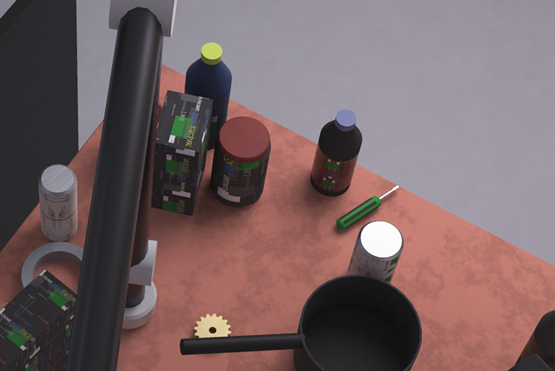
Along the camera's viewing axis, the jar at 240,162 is 6.8 ft out.
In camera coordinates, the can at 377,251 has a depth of 6.6 ft.
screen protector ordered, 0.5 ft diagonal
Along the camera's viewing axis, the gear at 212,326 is 6.7 ft out.
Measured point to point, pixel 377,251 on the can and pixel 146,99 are 2.1 ft apart.
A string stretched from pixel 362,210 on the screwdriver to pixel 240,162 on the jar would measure 0.7 ft.
